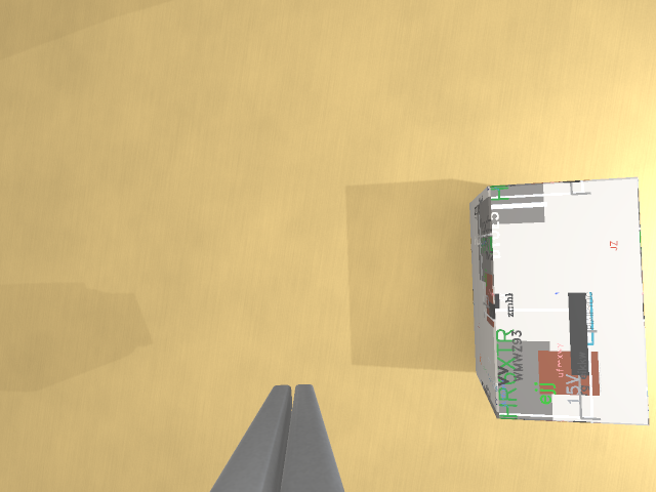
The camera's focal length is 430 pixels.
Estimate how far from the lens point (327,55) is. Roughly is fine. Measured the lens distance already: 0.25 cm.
It looks closer to 0.25 metres, so I'd double-check that 0.25 cm.
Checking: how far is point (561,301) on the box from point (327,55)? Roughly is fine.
0.18 metres
